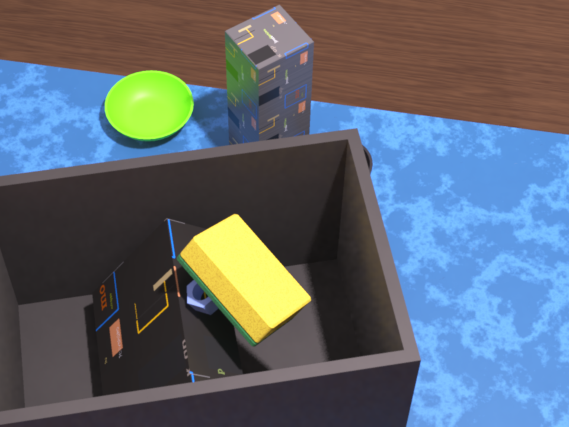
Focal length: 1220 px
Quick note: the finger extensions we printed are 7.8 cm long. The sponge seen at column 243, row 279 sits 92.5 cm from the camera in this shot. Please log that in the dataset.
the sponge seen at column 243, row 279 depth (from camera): 92.5 cm
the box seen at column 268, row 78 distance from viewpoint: 107.3 cm
